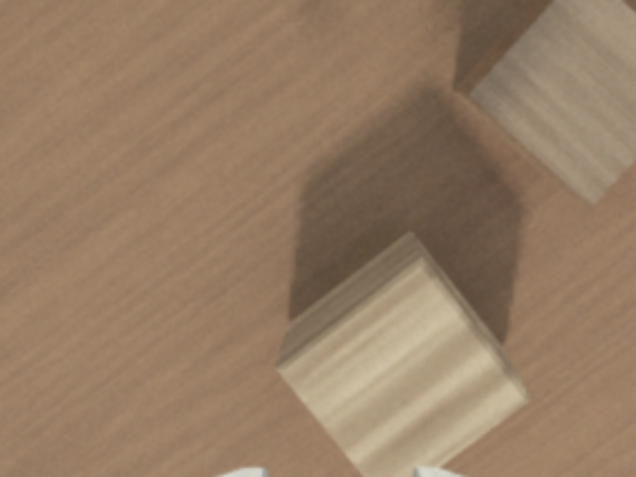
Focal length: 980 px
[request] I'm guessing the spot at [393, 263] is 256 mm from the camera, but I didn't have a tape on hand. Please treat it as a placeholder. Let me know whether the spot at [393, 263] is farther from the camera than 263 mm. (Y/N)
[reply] N
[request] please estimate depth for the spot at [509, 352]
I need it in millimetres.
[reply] 231 mm
